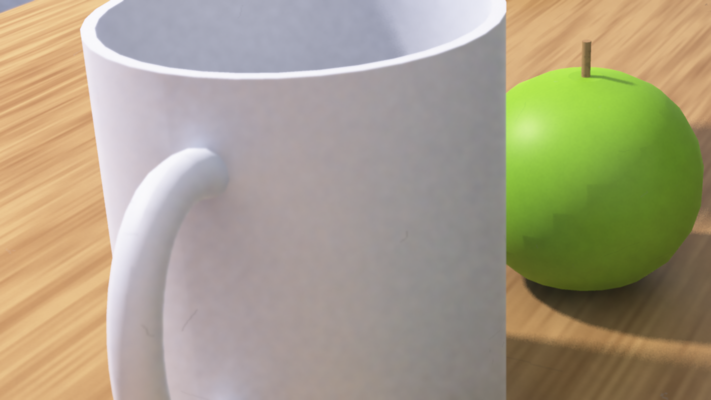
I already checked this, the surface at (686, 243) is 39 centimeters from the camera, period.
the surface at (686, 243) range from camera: 39 centimeters.
